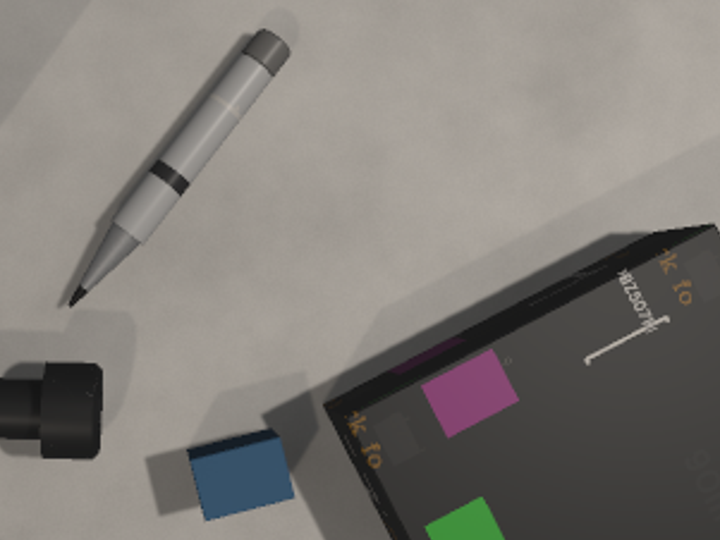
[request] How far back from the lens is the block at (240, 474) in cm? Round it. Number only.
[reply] 34
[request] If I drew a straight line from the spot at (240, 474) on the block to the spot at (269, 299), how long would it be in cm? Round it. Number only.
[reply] 6
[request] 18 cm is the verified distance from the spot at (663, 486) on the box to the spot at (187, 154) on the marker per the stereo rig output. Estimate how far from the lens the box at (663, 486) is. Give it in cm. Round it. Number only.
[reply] 35
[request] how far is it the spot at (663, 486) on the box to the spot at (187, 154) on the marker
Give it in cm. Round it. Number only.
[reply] 18
